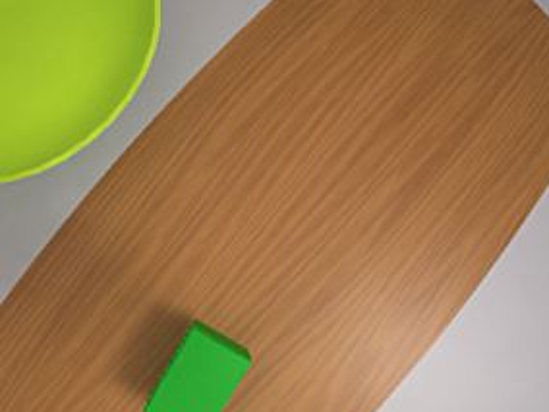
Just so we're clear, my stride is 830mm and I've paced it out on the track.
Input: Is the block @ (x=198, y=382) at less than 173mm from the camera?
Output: No
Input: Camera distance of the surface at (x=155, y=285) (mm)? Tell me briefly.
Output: It's about 256mm away.
